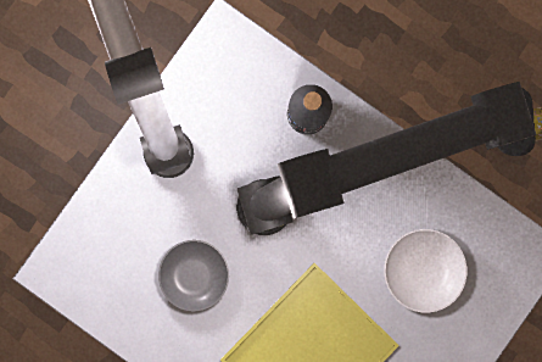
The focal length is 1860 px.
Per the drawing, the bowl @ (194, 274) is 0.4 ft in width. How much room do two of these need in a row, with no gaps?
0.8 ft
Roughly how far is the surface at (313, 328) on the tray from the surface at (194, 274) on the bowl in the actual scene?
0.8 ft
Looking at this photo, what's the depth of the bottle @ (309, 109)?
9.9 ft
